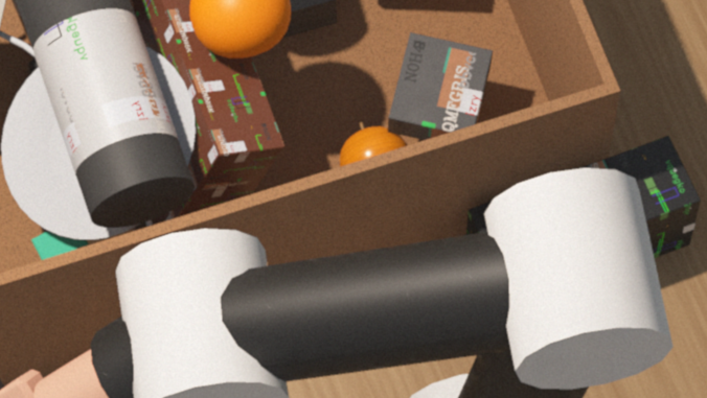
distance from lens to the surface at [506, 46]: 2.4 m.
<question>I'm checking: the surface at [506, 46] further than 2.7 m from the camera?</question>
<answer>No.</answer>
